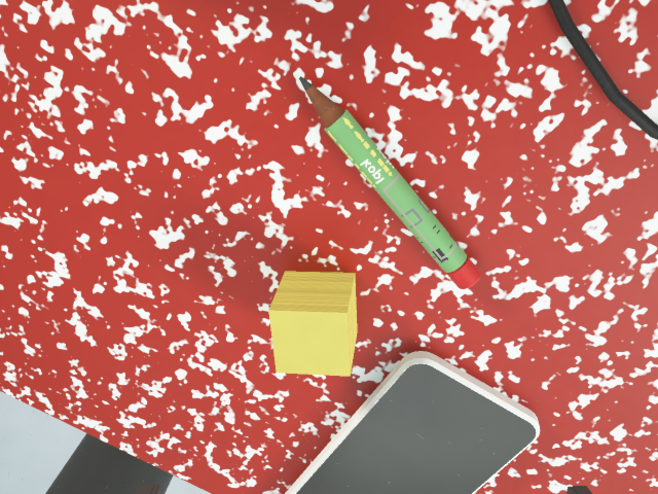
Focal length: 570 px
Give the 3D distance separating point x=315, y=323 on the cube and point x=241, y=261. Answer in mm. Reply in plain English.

Taking depth into account, point x=315, y=323 on the cube and point x=241, y=261 are 49 millimeters apart.

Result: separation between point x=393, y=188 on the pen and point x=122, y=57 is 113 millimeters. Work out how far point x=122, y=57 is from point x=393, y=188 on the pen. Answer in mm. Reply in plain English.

A string stretched from point x=393, y=188 on the pen to point x=122, y=57 would measure 113 millimeters.

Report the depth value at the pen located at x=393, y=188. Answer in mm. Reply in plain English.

The distance from the camera to the pen located at x=393, y=188 is 212 millimeters.

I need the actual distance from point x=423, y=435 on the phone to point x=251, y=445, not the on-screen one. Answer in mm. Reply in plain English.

A straight line from point x=423, y=435 on the phone to point x=251, y=445 would be 92 millimeters long.

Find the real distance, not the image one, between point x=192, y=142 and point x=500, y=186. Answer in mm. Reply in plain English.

Measured in 3D, the distance from point x=192, y=142 to point x=500, y=186 is 121 millimeters.

